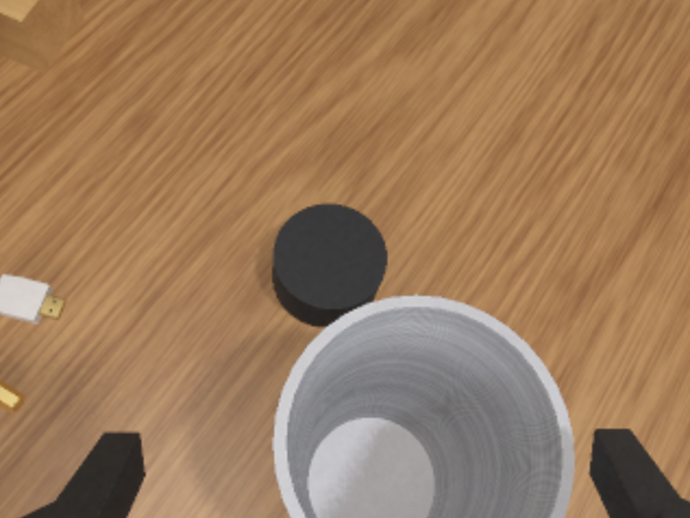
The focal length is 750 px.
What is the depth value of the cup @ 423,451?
Approx. 10.7 inches

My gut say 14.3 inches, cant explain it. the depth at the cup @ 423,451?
Approx. 10.7 inches

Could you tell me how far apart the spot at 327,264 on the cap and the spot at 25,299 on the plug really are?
Approx. 4.4 inches

